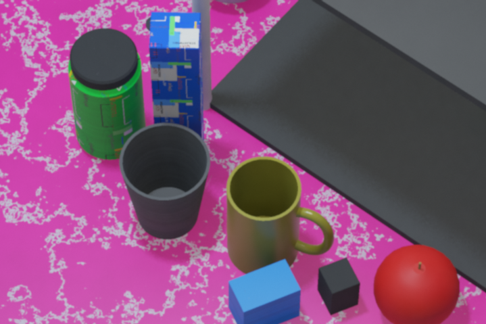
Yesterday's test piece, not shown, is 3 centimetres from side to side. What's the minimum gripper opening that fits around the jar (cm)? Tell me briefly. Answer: Close to 7 centimetres.
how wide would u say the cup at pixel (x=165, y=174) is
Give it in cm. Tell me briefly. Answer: The cup at pixel (x=165, y=174): about 8 centimetres.
